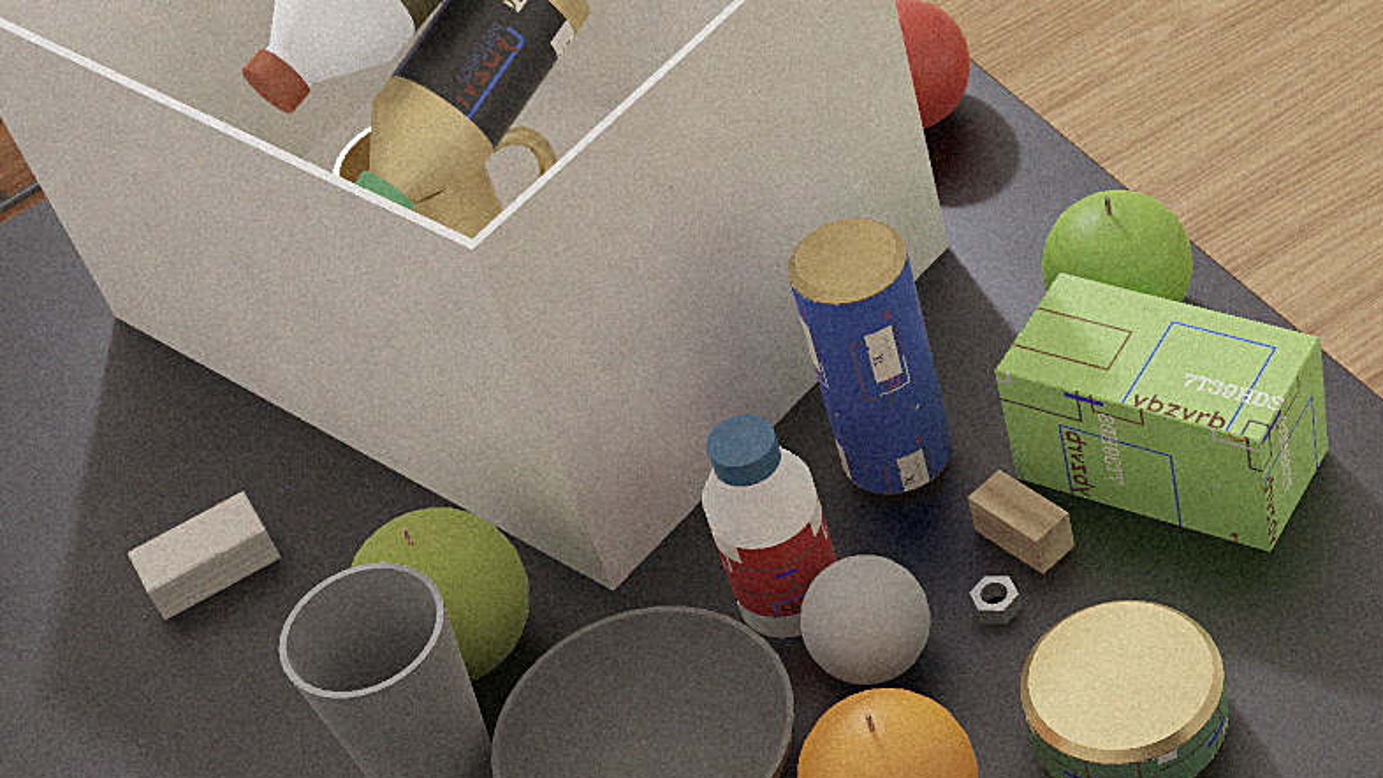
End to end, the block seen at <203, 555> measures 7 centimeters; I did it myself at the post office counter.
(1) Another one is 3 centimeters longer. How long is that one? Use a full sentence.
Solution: Going by the figure you gave, it's 10 centimeters.
